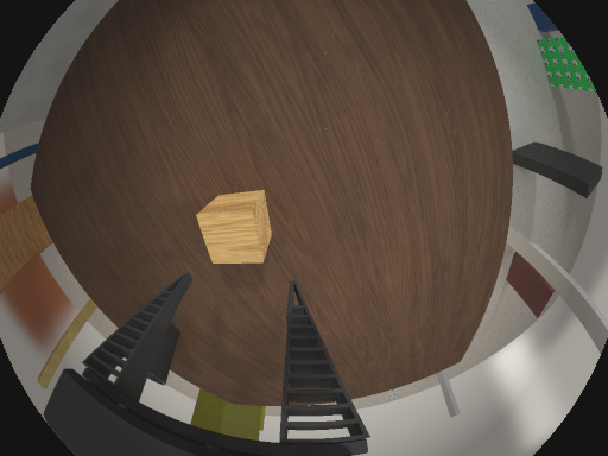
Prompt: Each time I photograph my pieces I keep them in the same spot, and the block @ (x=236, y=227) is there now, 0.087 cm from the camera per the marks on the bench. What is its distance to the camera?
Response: Roughly 12 cm. The 0.087 cm figure must have the wrong number or unit.

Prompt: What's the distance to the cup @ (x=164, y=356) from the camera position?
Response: Approximately 19.6 cm

